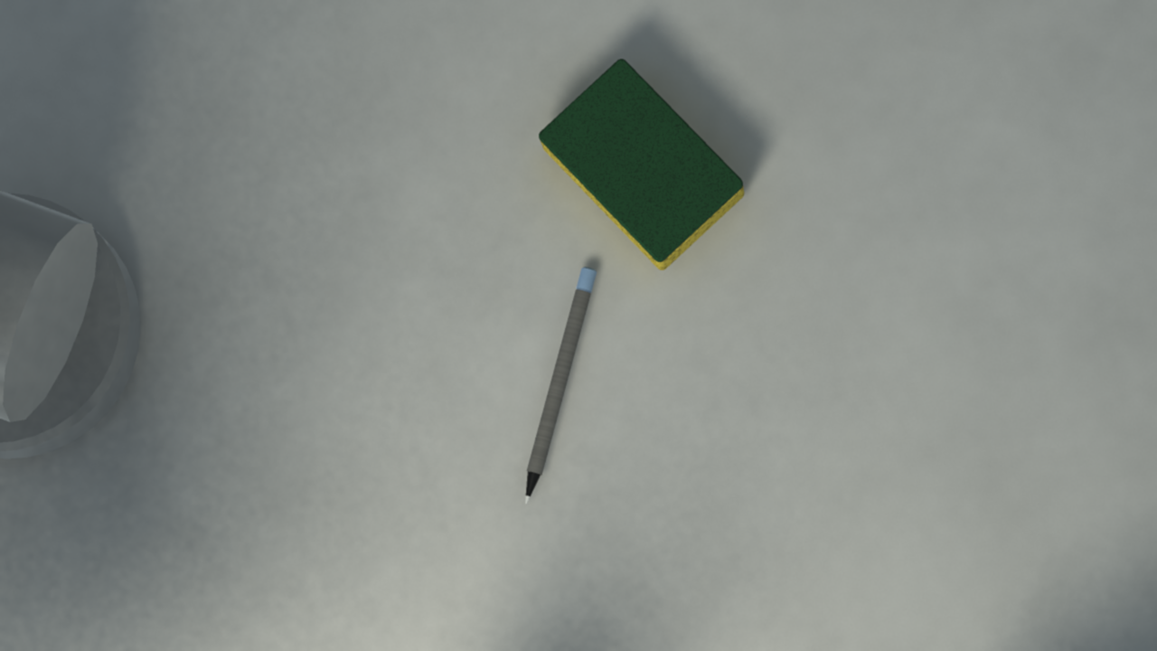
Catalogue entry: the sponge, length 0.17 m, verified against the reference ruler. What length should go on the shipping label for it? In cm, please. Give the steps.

Real size = 17.0 cm (given)
No estimate is needed, so the answer is 17.0 cm.
